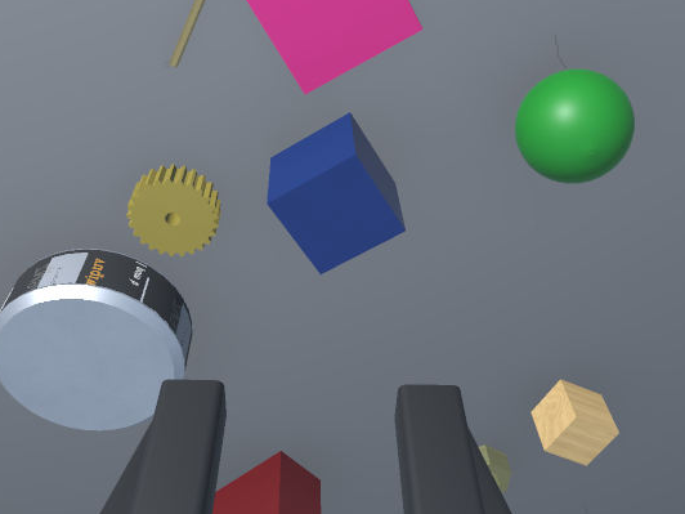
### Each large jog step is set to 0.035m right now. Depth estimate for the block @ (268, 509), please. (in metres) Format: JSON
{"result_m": 0.379}

